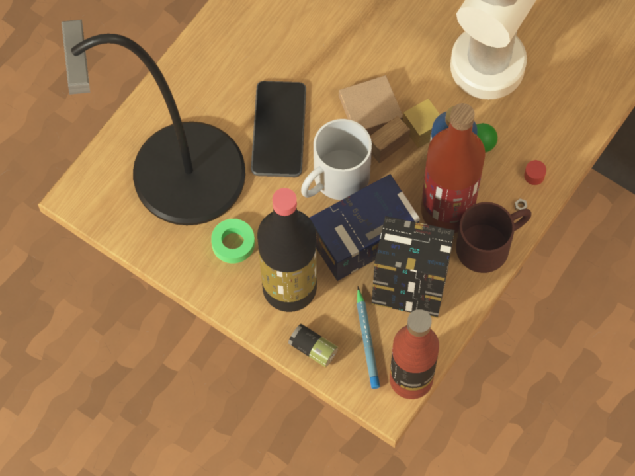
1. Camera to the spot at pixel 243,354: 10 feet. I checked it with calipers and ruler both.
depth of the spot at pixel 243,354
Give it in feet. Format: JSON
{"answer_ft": 10}
